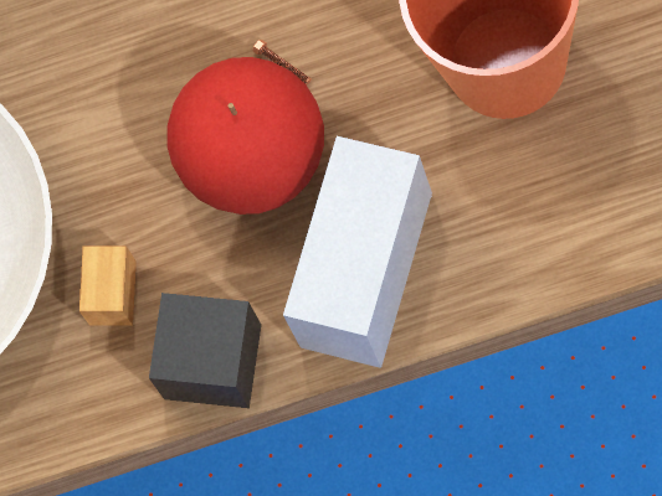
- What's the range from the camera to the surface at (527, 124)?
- 1.62 meters
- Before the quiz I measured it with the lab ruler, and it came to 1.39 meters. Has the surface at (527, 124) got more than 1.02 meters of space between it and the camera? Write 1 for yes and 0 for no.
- 1
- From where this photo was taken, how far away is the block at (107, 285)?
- 1.37 meters
